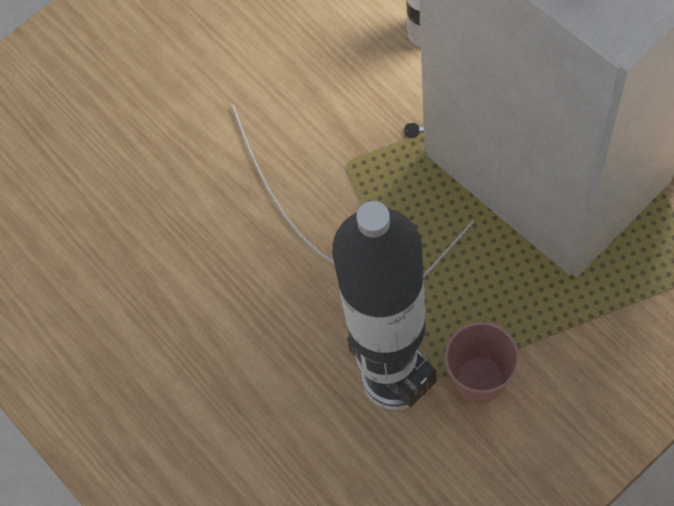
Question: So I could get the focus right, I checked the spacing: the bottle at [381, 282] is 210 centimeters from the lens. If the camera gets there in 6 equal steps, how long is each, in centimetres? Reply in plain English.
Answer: Going by the figure you gave, it's 35 centimeters.

